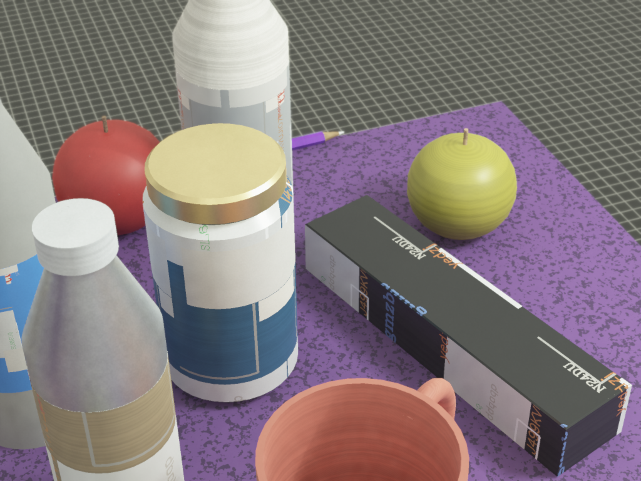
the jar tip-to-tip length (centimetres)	14.1
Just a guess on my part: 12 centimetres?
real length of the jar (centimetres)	14.1
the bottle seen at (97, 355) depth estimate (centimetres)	42.5
